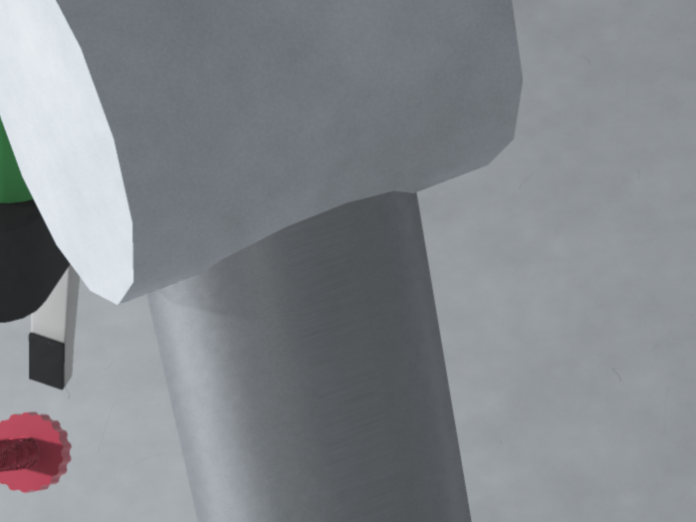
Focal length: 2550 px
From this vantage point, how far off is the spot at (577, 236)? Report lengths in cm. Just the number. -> 169.2
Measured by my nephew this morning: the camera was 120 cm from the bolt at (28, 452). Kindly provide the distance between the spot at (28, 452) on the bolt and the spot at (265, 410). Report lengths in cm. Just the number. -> 50
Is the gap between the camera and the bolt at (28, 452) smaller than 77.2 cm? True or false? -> False
